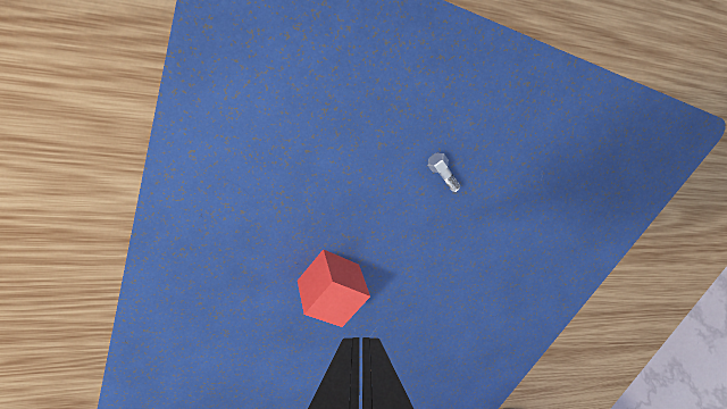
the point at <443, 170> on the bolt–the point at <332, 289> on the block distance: 8.9 centimeters
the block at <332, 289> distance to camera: 26.7 centimeters
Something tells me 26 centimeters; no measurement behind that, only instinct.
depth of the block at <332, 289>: 26.7 centimeters
